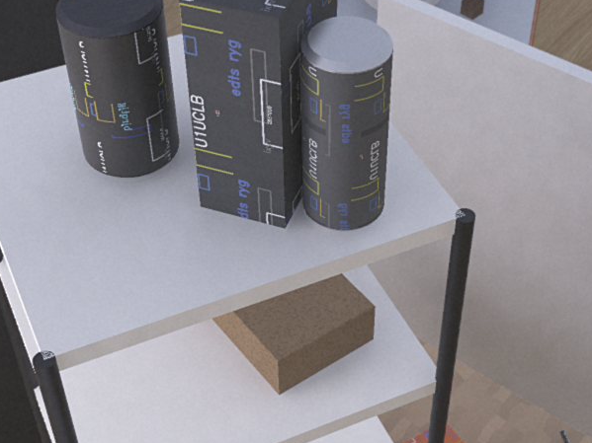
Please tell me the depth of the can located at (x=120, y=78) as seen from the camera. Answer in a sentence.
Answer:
The camera sees the can located at (x=120, y=78) at a depth of 69.5 cm.
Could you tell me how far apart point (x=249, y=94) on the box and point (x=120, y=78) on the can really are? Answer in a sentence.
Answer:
Between point (x=249, y=94) on the box and point (x=120, y=78) on the can, the distance is 9.3 cm.
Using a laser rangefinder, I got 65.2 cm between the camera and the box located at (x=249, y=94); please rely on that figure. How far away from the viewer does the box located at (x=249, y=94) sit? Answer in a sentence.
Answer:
The depth of the box located at (x=249, y=94) is 65.2 cm.
